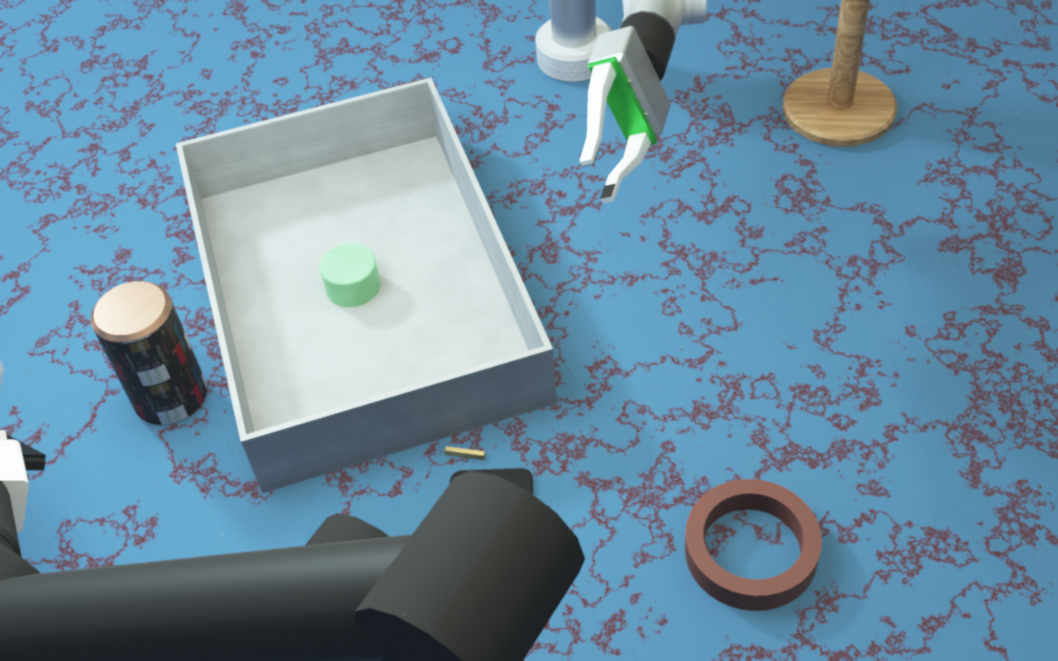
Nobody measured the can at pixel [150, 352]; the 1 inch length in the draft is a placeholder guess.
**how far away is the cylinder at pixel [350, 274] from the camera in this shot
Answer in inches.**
Approx. 45.6 inches

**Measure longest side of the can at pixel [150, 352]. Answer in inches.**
Approx. 5.2 inches

